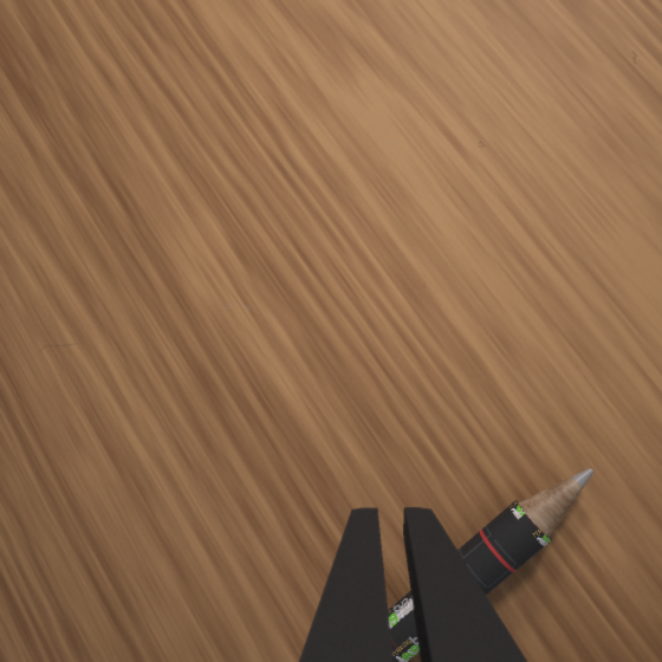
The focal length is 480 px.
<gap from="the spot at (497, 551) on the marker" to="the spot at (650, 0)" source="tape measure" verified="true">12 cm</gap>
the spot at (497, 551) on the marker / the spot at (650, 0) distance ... 12 cm
